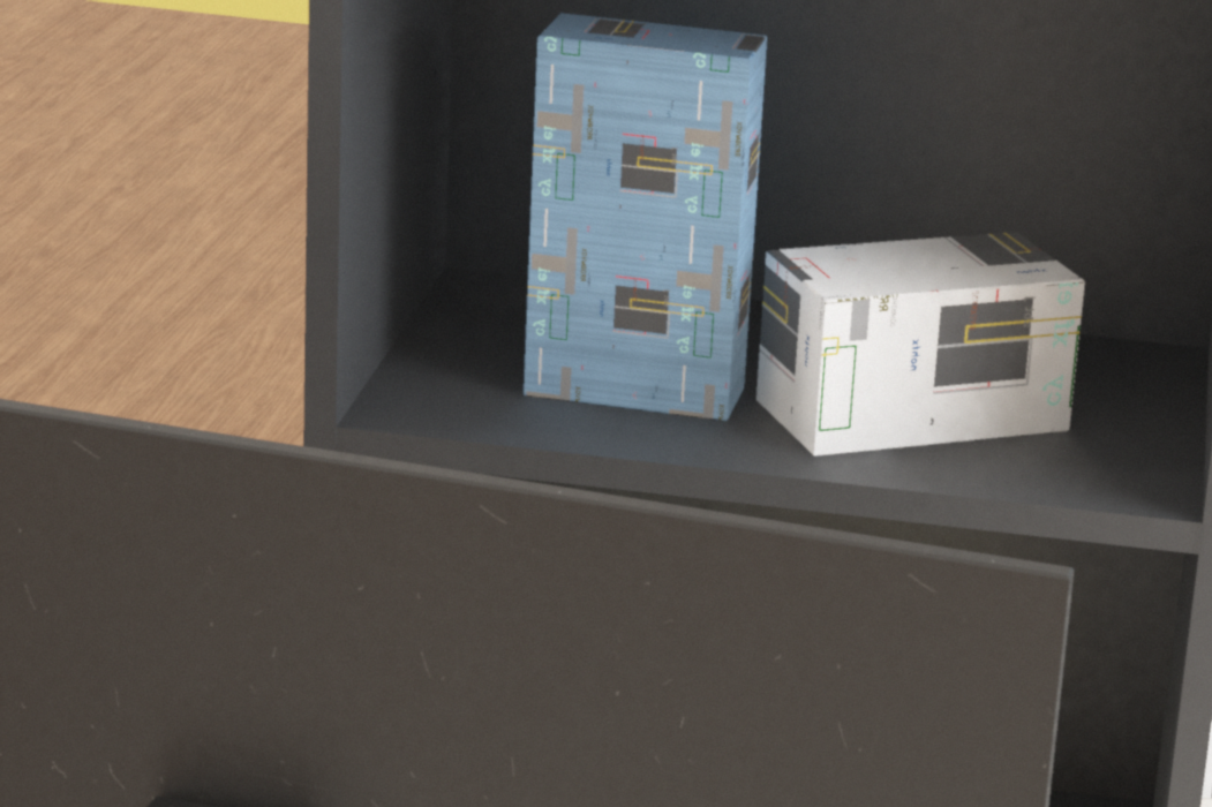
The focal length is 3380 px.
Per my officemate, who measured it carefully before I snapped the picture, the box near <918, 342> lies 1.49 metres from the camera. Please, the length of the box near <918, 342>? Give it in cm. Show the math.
Distance from the camera ≈ 149.0 cm (as stated)
Edges: (760, 355), (1079, 331)
Size in pixels = sqrt((1079 - 760)^2 + (355 - 331)^2) = 320 px
Physical size = distance from the camera * size in pixels / focal length = 149.0 * 320 / 3380 = 14.1 cm
